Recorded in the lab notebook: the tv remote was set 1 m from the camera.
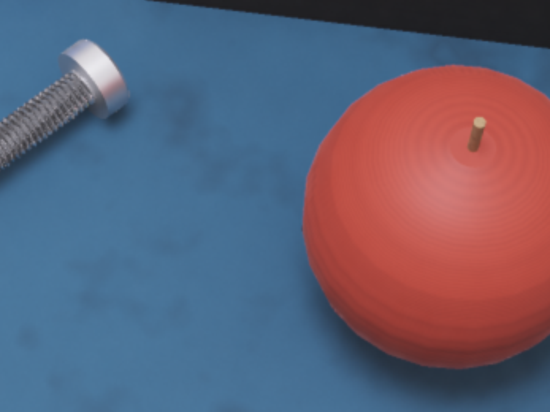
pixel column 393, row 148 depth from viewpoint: 0.38 m
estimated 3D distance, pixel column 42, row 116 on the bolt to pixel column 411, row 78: 0.09 m
